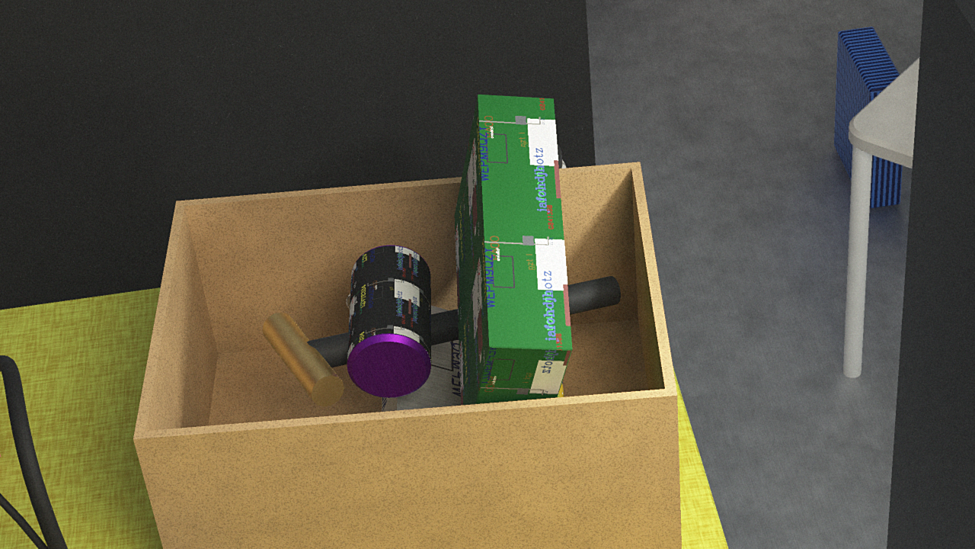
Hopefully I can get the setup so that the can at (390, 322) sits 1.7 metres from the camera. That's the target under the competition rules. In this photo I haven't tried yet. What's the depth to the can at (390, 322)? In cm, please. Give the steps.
Physical size ~ 6.5 cm
Edges: (349, 321), (430, 321)
Size in pixels = 430 - 349 = 81 px
Focal length ~ 1870 px
Distance = focal length * physical size / size in pixels = 1870 * 6.5 / 81 = 150.1 cm
